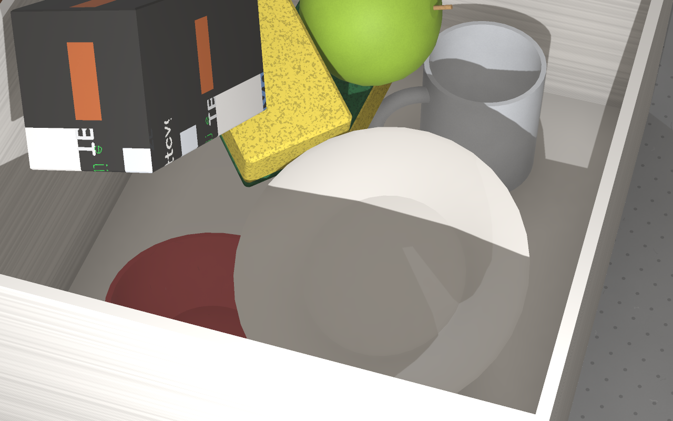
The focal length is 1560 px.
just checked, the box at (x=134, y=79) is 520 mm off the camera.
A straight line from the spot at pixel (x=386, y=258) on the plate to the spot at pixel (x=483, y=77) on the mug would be 158 mm long.
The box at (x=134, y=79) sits 520 mm from the camera.
